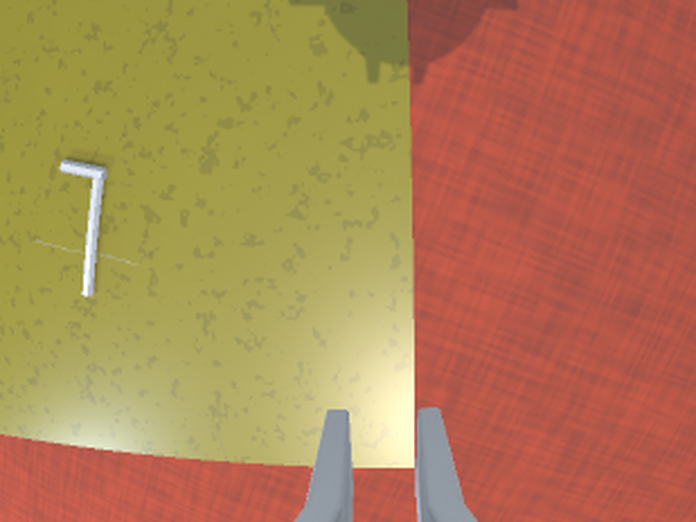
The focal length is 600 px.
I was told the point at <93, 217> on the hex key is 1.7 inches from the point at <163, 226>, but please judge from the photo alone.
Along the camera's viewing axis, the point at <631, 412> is 11.2 inches out.
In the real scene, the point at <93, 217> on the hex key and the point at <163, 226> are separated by 1.5 inches, point to point.
